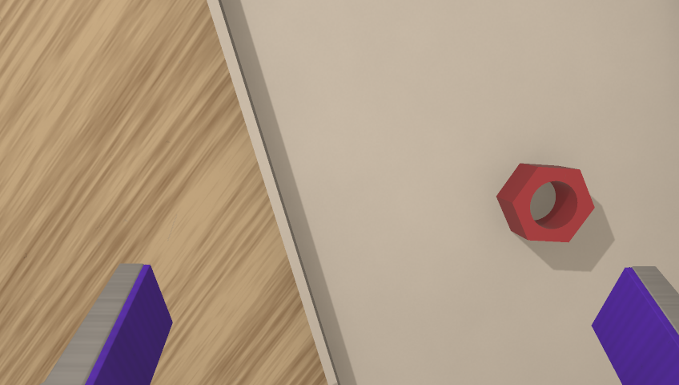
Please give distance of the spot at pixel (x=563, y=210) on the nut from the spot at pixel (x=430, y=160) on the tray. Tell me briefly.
5.1 cm
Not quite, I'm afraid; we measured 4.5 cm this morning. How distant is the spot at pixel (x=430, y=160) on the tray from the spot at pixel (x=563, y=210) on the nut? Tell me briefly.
Straight line: 4.5 cm.
